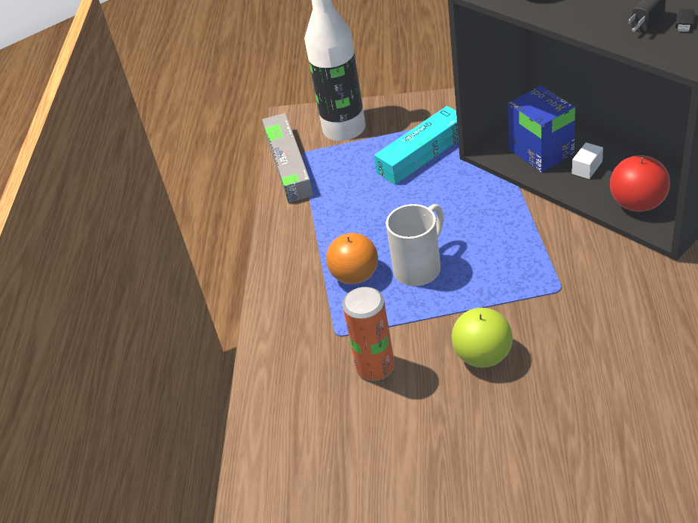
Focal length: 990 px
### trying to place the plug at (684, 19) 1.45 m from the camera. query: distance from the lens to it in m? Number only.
1.26

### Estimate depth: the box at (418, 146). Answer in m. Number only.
1.59

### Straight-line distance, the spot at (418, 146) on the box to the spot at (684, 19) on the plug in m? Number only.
0.47

